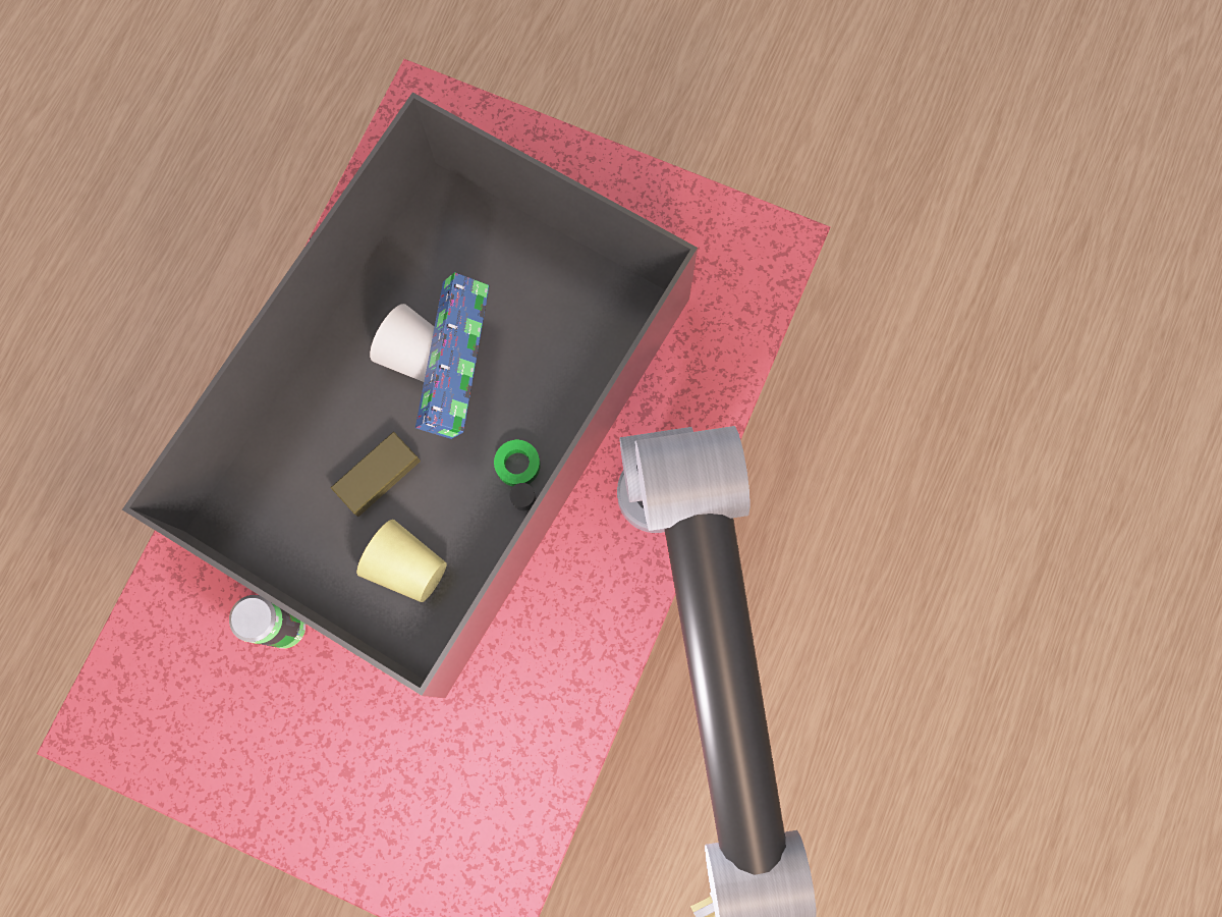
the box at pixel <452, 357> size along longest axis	0.2 metres
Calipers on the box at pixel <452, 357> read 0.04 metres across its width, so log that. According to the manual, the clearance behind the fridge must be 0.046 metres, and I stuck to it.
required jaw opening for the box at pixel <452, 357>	0.04 metres
